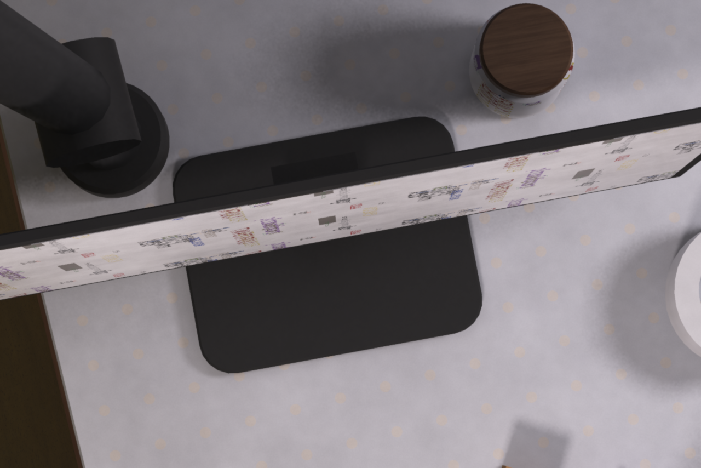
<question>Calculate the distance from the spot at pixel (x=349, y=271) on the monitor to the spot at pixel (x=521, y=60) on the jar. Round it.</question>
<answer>0.2 meters</answer>
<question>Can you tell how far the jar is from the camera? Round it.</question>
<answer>1.5 meters</answer>
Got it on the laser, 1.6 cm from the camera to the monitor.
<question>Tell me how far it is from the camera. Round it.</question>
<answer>Roughly 1.6 meters. The 1.6 cm figure must have the wrong number or unit.</answer>
